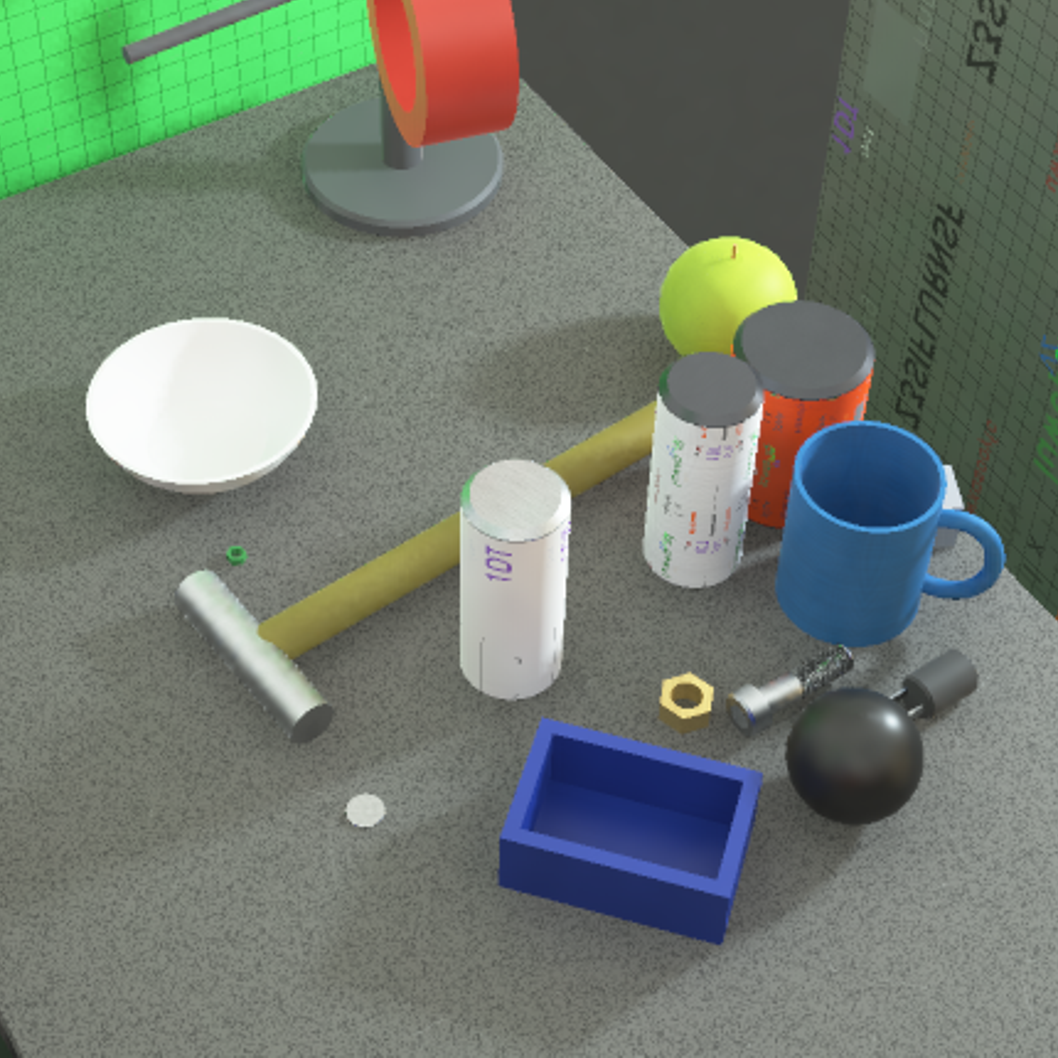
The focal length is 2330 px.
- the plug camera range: 118 centimetres.
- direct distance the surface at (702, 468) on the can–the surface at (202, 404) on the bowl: 32 centimetres.
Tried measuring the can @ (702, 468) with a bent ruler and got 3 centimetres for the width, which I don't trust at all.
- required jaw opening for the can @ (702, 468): 5 centimetres.
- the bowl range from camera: 135 centimetres.
